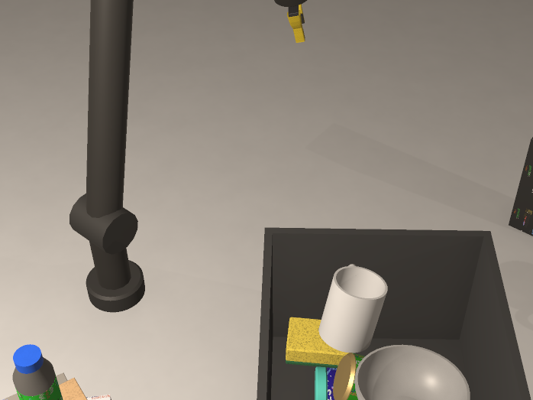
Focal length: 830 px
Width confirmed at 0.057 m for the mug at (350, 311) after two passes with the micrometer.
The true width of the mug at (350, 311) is 0.057 m.
